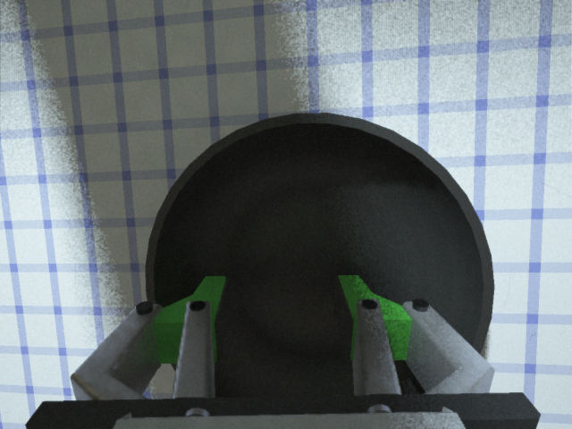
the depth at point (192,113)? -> 13.2 centimeters, roughly.
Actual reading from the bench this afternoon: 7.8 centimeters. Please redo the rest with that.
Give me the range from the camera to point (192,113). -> 7.8 centimeters, as you mentioned.
